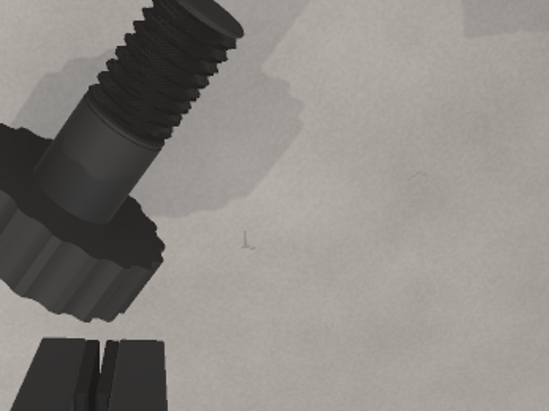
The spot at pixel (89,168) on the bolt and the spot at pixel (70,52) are 2.8 centimetres apart.
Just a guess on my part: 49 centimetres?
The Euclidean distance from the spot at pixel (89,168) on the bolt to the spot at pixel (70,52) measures 2.8 centimetres.
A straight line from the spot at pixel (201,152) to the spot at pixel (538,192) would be 7 centimetres long.
